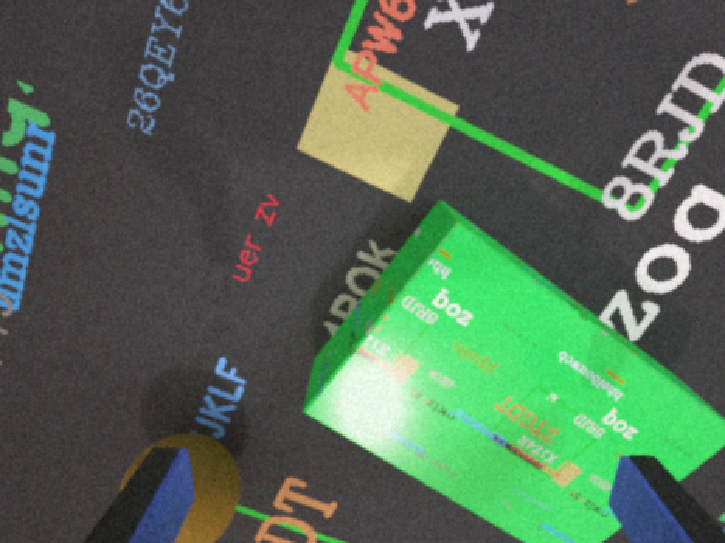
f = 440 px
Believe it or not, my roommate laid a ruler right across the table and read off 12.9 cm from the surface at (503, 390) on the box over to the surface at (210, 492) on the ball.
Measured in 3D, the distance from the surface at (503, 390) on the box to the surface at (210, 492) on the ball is 12.9 cm.
